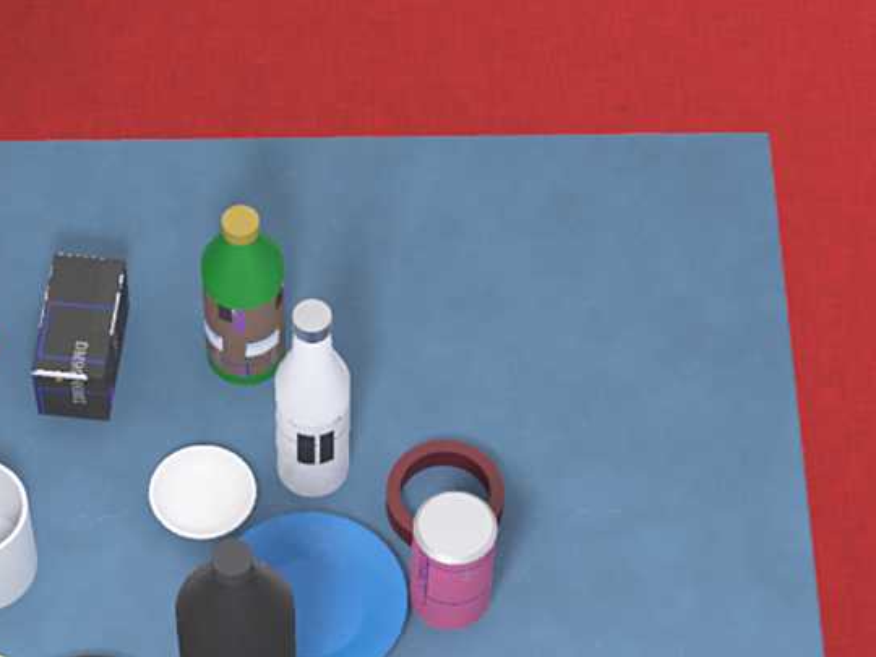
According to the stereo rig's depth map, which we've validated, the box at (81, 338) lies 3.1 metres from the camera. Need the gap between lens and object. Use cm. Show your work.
Distance from the camera = 310.0 cm (your figure)
There's nothing to calculate: the depth is 310.0 cm.
